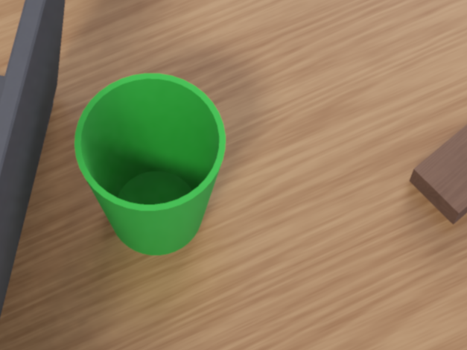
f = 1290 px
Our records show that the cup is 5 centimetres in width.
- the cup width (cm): 5
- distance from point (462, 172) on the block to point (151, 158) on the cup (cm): 12
